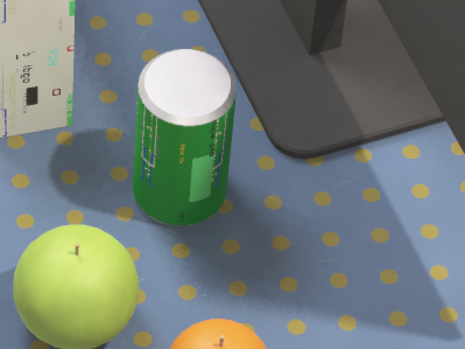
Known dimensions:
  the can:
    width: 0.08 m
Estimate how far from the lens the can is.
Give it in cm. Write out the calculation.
Actual size = 8.0 cm (from the question)
Edge pixels: (135, 135), (230, 140)
Apparent size = √((230 - 135)² + (140 - 135)²) = 95 px
Focal length ≈ 2710 px
Depth = focal length · actual size / apparent size = 2710 · 8.0 / 95 = 228.2 cm
